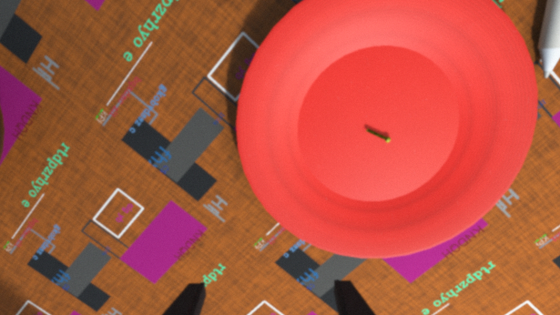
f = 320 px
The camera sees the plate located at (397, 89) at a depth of 9.9 in.
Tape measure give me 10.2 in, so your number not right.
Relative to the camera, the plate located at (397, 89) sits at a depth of 10.2 in.
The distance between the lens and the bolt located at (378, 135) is 10.5 in.
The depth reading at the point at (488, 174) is 10.5 in.
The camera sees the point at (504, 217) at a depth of 11.5 in.
